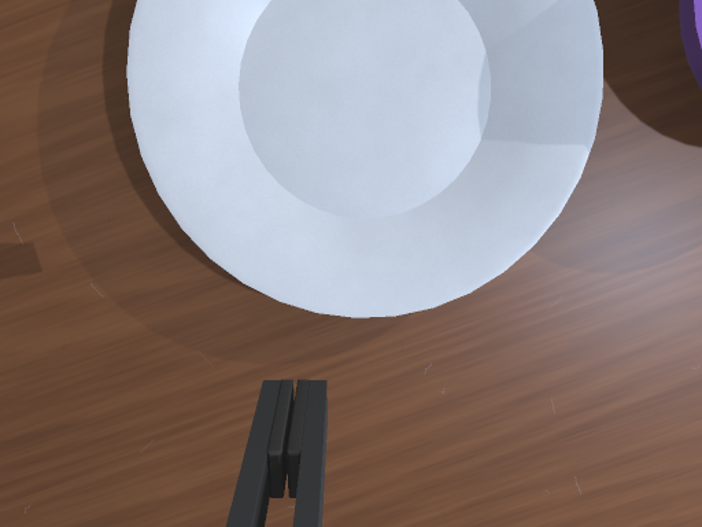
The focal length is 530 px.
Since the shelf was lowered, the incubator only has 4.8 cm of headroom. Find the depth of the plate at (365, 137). Maybe 22.8 cm.
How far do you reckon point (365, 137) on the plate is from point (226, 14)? They're about 7.5 cm apart.
